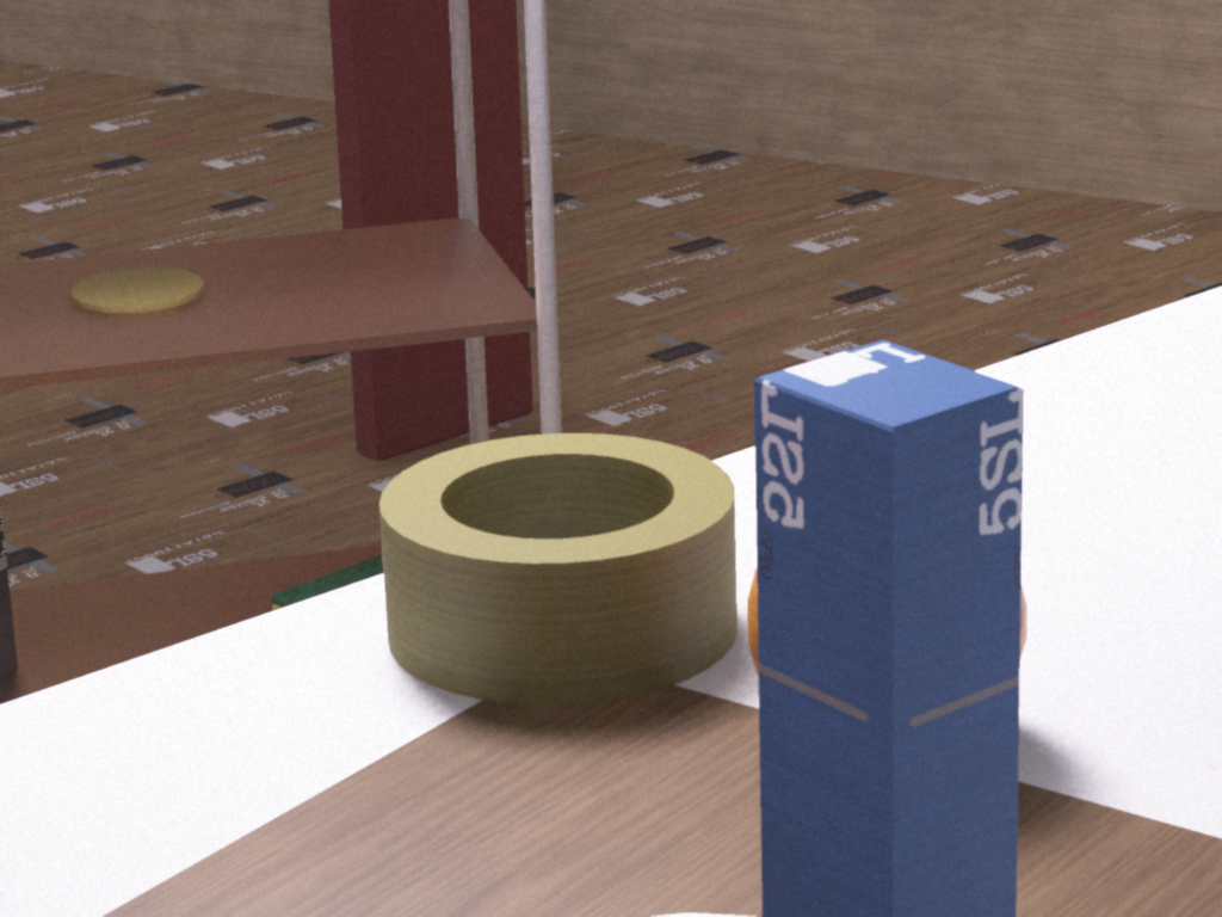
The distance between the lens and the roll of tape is 99.8 cm.
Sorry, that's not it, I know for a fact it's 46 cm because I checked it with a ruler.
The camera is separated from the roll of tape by 46 cm.
